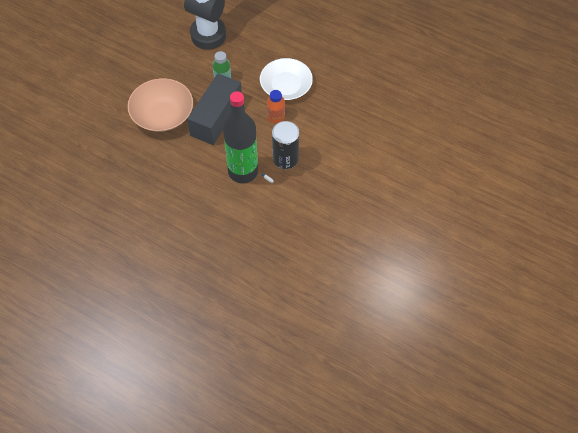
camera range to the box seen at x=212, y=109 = 6.6 feet
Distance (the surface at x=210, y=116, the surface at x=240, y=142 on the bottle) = 0.7 feet
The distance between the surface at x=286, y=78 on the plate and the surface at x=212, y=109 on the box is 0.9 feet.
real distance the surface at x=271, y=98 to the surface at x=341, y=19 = 1.4 feet
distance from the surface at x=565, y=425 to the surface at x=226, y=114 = 3.8 feet
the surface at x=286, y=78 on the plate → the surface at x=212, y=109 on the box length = 0.9 feet
